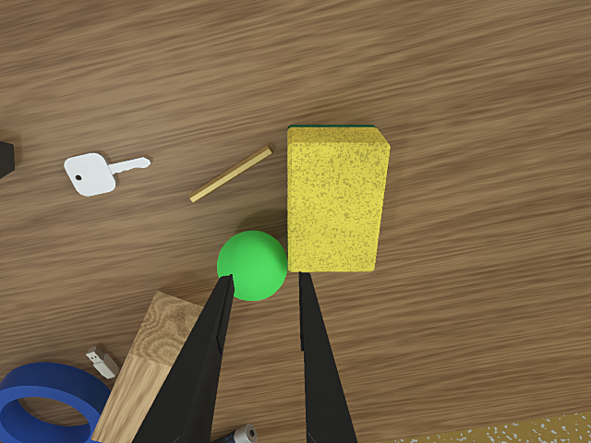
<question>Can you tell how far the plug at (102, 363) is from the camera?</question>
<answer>around 32.8 centimeters</answer>
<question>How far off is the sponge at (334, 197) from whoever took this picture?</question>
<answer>around 22.5 centimeters</answer>
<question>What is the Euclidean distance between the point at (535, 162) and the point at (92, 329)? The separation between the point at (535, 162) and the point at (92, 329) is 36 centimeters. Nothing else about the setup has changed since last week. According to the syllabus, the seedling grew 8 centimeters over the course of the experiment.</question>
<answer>36 centimeters</answer>
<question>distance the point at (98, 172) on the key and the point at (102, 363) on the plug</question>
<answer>around 17.3 centimeters</answer>
